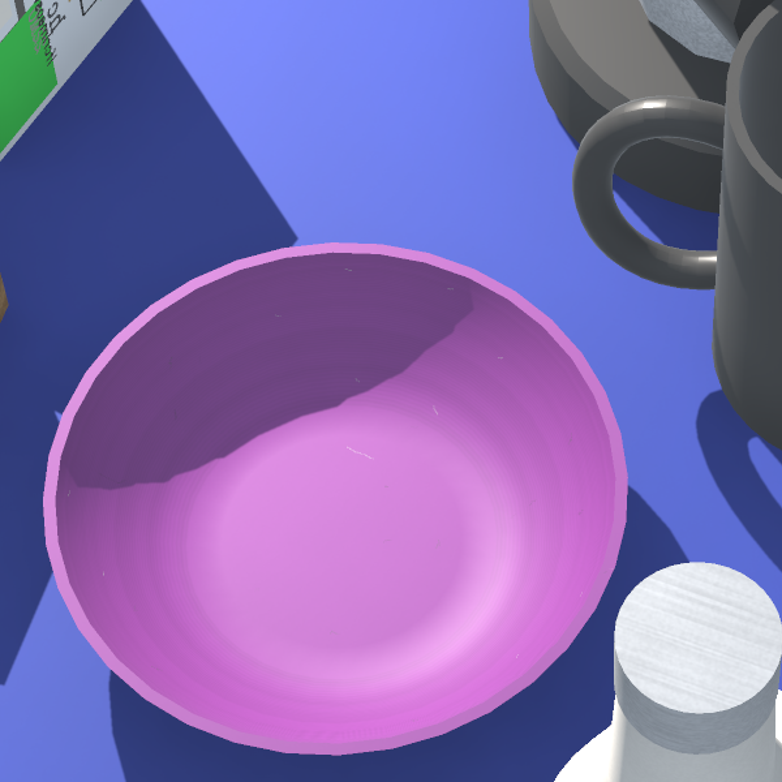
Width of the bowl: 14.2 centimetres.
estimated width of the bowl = 14.2 centimetres
